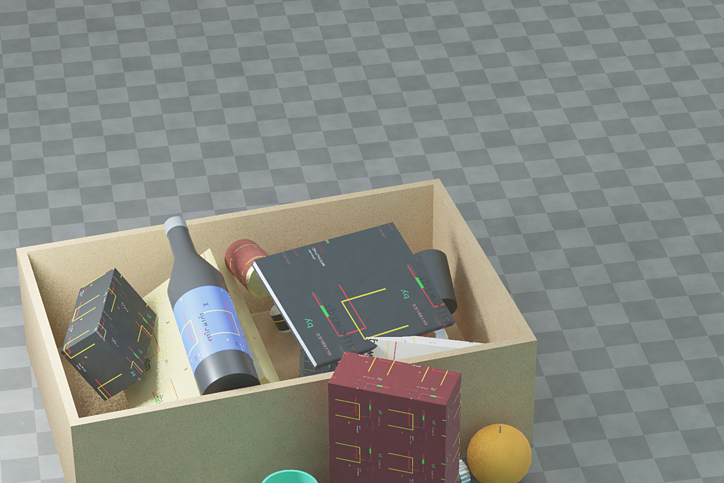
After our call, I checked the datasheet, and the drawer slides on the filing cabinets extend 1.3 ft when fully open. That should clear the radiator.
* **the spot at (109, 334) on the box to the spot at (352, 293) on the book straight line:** 1.1 ft
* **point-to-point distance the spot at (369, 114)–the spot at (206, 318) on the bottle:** 3 ft
